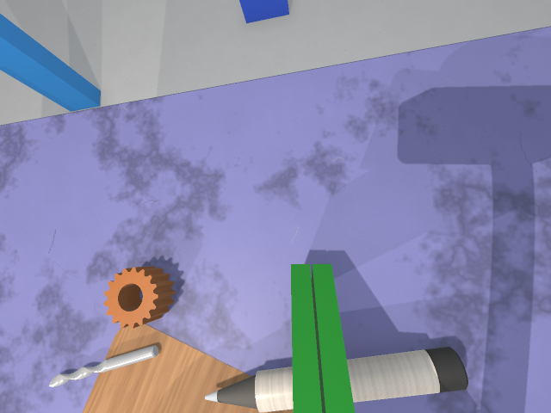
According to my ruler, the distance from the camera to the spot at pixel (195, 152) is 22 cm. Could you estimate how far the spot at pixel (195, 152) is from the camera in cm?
22 cm
